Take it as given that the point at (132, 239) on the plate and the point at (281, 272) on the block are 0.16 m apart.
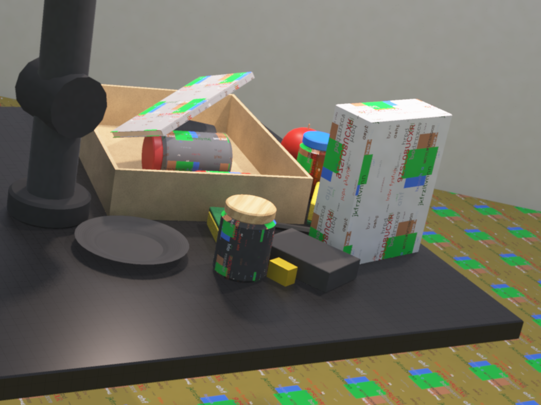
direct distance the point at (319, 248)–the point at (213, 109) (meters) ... 0.41
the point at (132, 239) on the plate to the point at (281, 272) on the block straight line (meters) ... 0.16
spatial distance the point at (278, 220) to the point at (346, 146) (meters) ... 0.16
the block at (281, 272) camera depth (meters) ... 1.09
